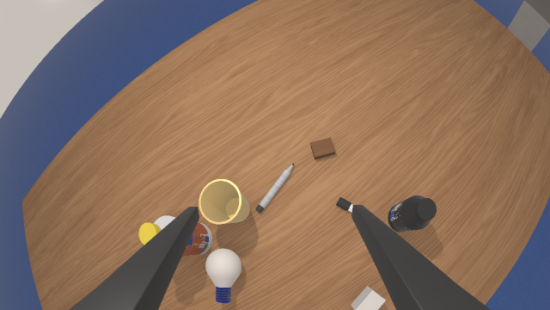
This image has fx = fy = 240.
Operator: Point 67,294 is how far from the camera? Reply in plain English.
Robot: Its depth is about 38.1 cm.
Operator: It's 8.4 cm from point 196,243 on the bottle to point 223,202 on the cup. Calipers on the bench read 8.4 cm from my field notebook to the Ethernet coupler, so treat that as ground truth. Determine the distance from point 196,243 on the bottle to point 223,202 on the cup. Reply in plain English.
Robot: 8.4 cm
